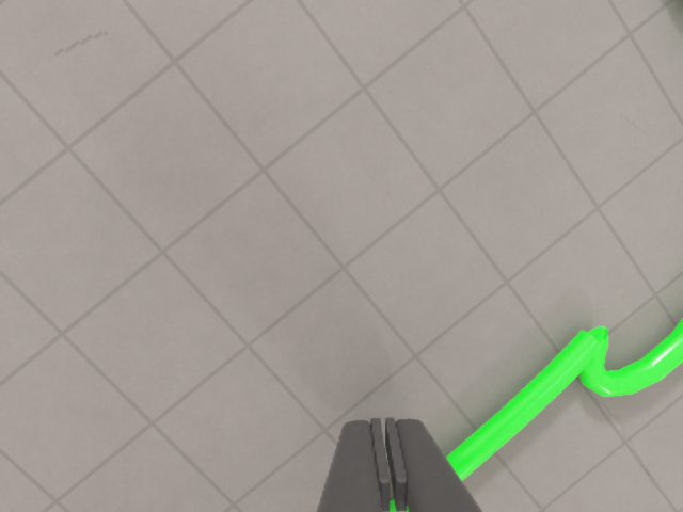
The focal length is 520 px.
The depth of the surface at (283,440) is 114 mm.
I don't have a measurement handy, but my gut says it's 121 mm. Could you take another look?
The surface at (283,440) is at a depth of 114 mm.
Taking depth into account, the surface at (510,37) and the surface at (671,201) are 52 mm apart.
